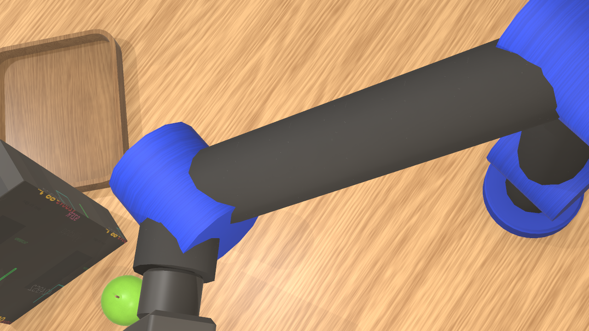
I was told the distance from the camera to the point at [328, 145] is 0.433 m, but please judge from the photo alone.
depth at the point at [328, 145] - 0.604 m
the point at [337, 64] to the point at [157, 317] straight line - 0.598 m
